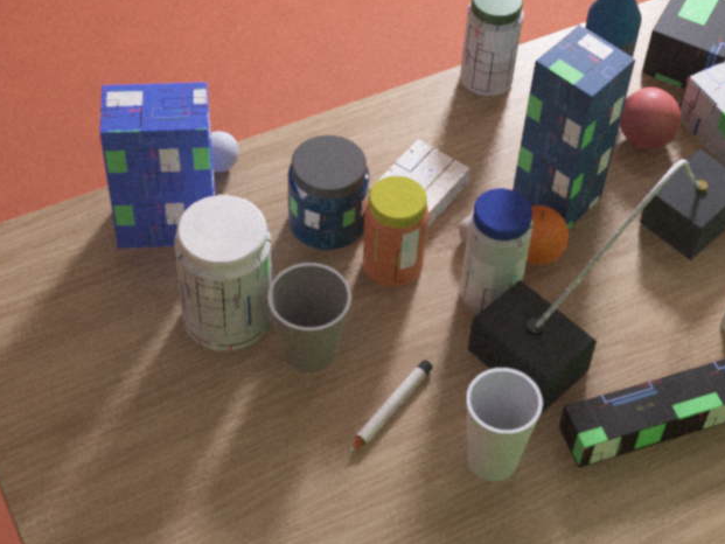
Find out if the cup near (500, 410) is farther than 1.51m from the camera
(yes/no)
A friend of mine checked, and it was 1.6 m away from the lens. yes
